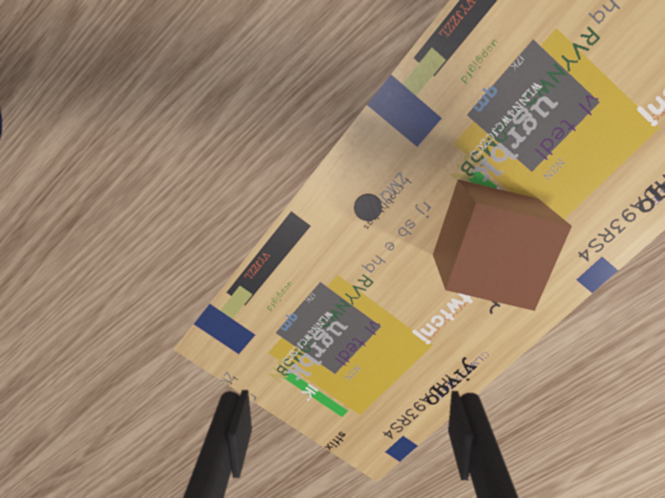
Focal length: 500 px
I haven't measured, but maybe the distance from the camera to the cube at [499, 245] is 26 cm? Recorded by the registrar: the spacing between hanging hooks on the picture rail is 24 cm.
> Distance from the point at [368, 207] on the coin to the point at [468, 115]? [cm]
9.2 cm
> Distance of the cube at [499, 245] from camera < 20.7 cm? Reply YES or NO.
NO
